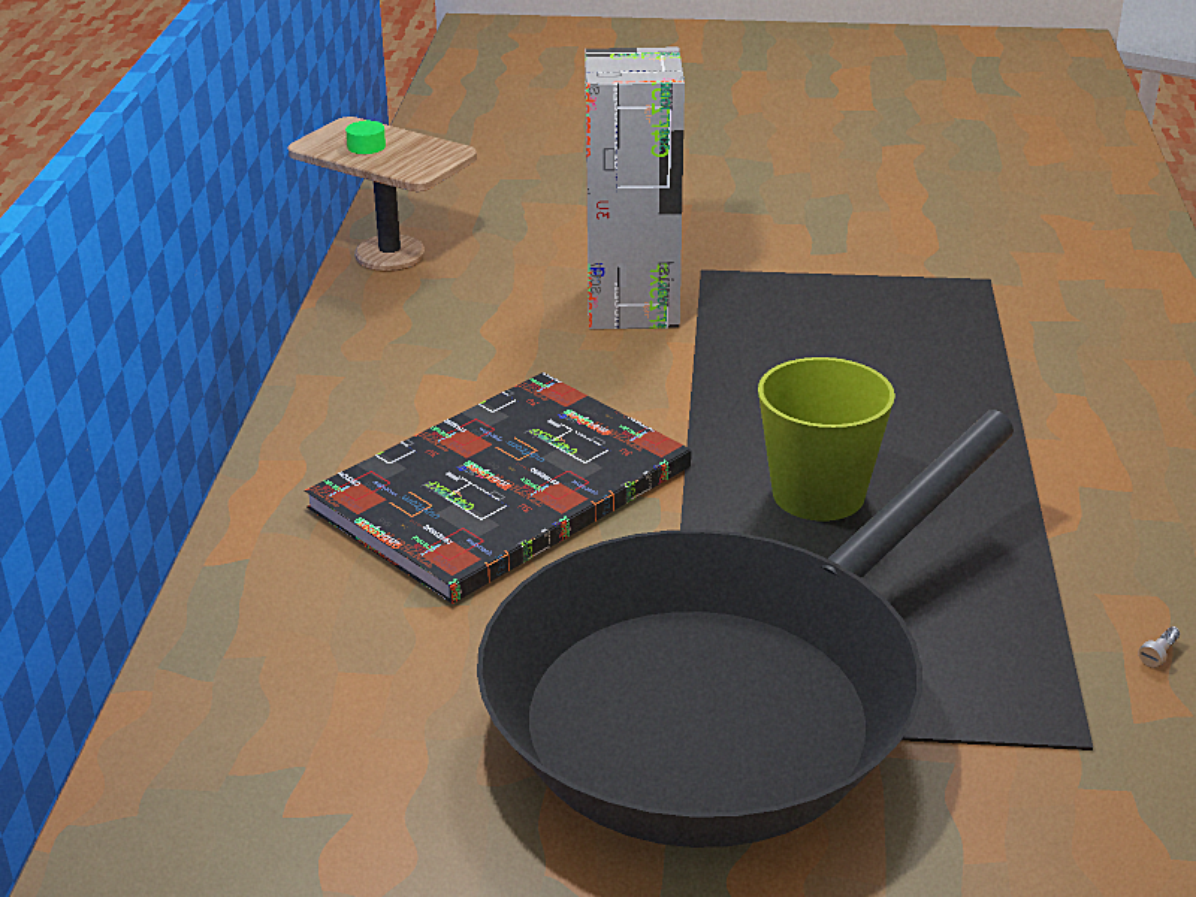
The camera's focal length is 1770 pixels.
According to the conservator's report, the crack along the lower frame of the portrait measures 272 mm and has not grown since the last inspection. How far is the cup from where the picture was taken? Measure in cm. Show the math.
Physical size ≈ 10.7 cm
Opposite edges: (825, 358), (825, 519)
Size in the image = 519 - 358 = 161 px
Distance = focal length * physical size / size in the image = 1770 * 10.7 / 161 = 117.6 cm
